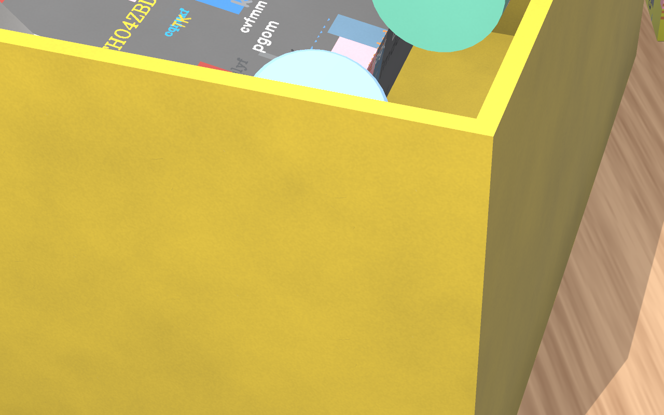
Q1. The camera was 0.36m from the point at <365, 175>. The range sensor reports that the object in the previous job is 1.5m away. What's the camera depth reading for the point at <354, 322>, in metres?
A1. approximately 0.4m

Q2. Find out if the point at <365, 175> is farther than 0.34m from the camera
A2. yes

